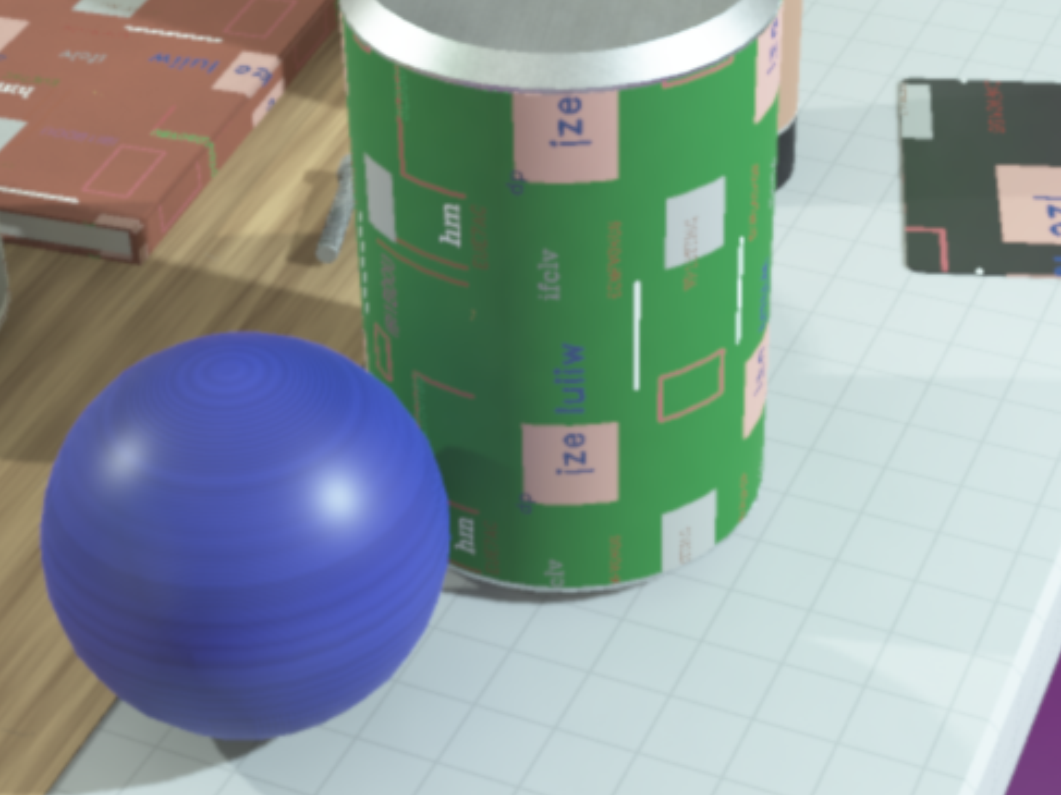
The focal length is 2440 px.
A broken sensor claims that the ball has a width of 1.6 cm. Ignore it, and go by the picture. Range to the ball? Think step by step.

Physical size ≈ 6.5 cm
Opposite edges: (40, 535), (447, 535)
Size in pixels = 447 - 40 = 407 px
Distance = focal length · physical size / size in pixels = 2440 · 6.5 / 407 = 39.0 cm
